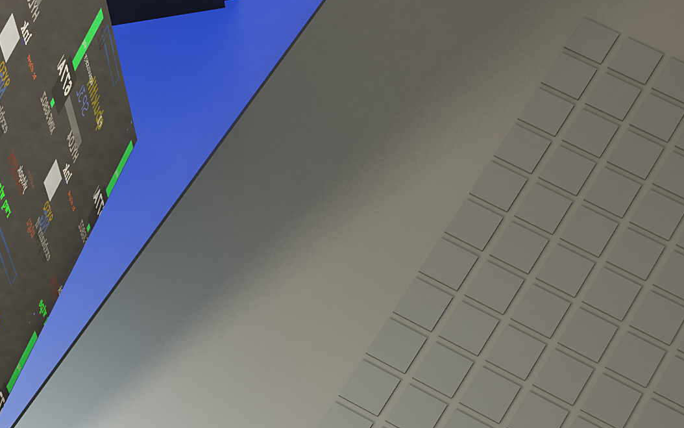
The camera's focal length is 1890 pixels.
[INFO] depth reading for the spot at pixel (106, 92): 0.683 meters.
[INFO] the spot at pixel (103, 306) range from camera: 0.687 meters.
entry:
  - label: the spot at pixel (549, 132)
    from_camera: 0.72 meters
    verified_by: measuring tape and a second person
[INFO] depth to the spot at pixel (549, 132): 0.72 meters.
